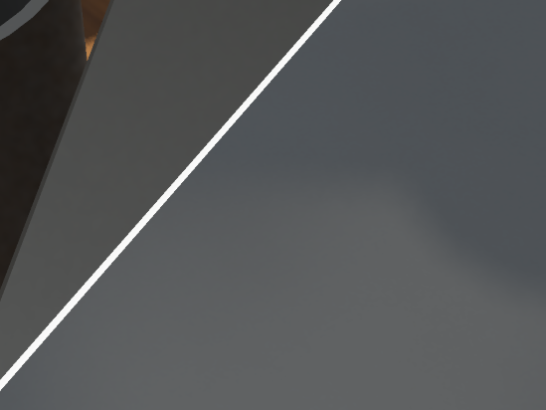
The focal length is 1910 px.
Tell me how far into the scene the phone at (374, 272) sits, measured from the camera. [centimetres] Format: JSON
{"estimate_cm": 27.1}
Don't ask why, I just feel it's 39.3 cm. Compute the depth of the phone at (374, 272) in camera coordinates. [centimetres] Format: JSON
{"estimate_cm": 27.1}
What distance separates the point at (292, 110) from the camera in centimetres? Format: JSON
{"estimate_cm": 29.4}
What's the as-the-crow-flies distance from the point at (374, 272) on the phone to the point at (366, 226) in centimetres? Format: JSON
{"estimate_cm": 0.9}
